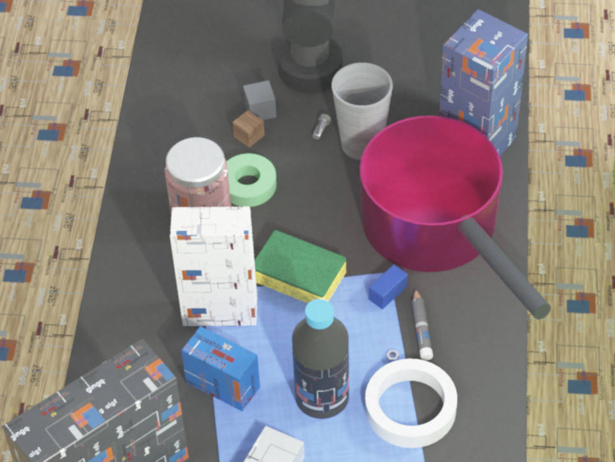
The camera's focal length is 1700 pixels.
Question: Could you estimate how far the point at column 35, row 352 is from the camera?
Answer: 10.2 feet

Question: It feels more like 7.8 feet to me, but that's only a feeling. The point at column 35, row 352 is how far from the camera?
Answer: 10.2 feet

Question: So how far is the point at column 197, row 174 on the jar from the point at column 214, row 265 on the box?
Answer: 0.5 feet

